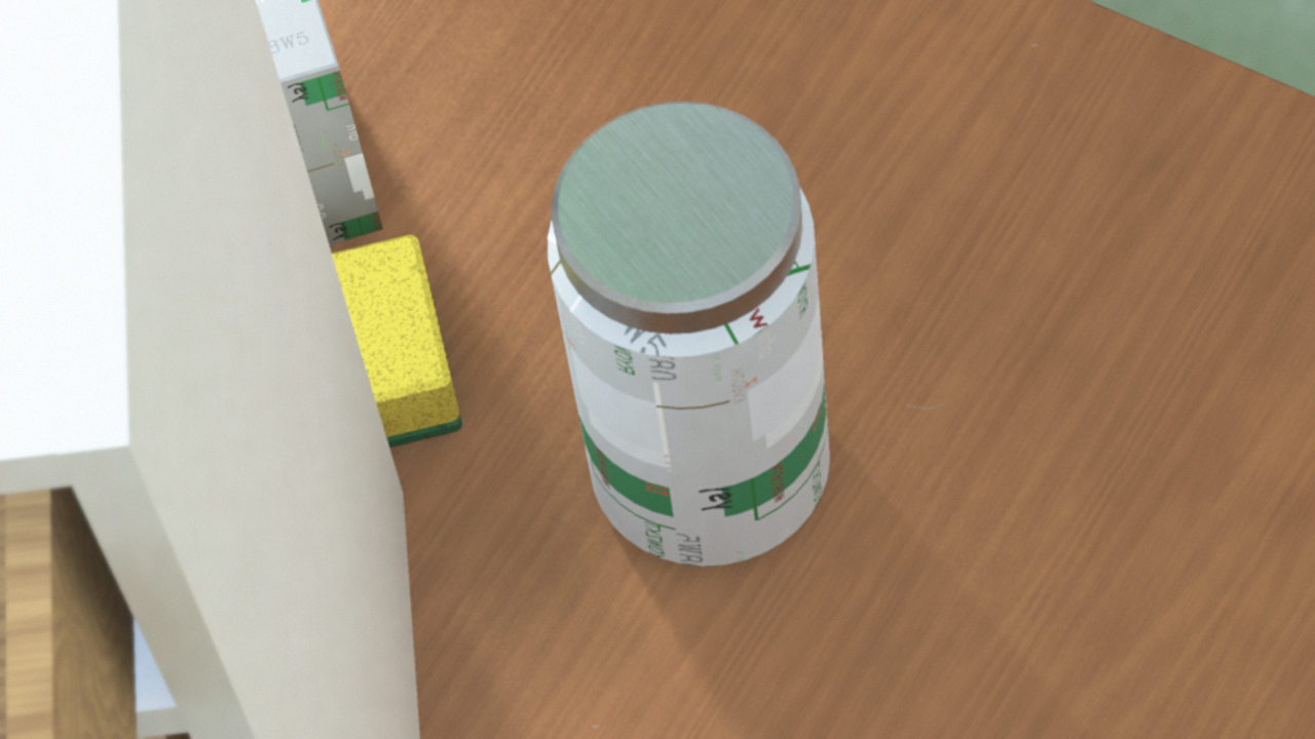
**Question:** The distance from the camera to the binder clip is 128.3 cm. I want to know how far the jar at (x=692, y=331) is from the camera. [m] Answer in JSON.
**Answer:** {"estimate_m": 0.932}

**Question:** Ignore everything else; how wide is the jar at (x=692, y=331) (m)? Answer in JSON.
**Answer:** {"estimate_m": 0.071}

